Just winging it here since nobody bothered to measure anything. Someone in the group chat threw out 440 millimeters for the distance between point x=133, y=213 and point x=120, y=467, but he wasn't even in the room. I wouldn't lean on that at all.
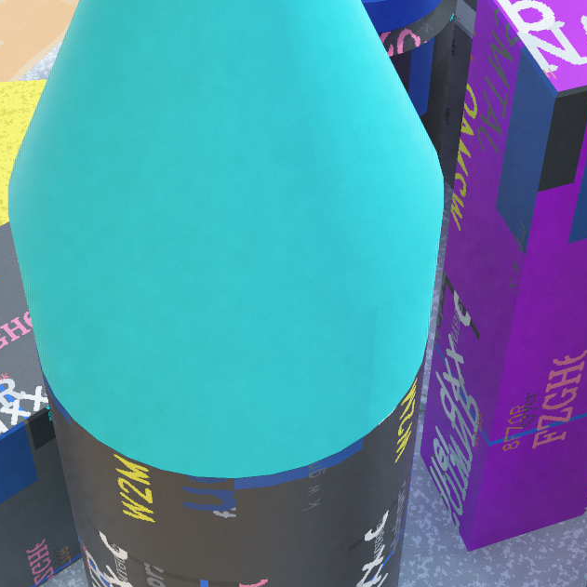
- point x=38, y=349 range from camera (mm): 260
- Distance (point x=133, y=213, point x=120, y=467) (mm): 61
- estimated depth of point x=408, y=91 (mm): 415
